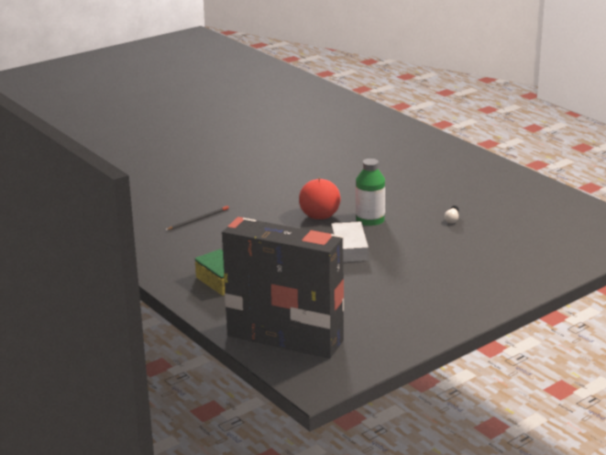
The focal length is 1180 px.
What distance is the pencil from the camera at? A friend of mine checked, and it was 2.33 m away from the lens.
Depth: 2.33 m.

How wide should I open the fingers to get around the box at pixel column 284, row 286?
0.2 m

